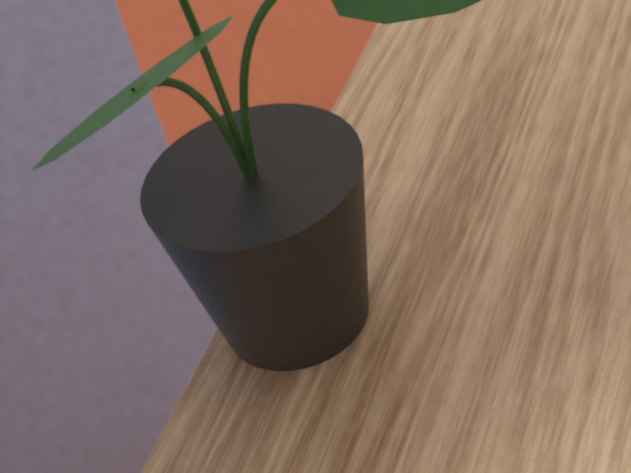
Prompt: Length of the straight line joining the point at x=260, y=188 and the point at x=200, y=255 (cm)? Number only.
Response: 4.5

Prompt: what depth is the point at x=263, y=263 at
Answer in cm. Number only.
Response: 58.4

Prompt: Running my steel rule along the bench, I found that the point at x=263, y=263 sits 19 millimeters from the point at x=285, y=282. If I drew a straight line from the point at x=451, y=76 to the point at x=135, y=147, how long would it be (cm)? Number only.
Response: 36.1

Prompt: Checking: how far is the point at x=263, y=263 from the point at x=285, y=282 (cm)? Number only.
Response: 1.9

